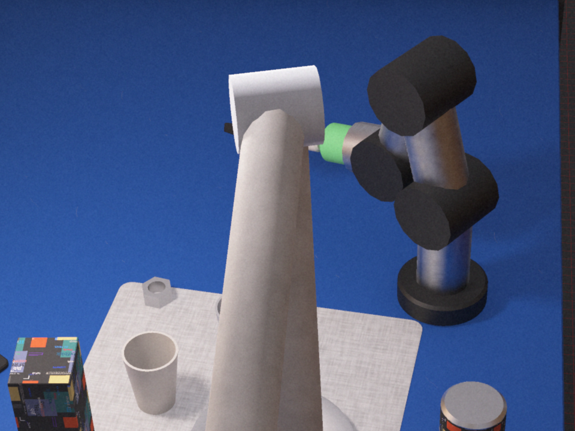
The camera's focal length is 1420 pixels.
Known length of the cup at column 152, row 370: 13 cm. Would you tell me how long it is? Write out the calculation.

Real size = 13.0 cm, as given
So the length is 13.0 cm.
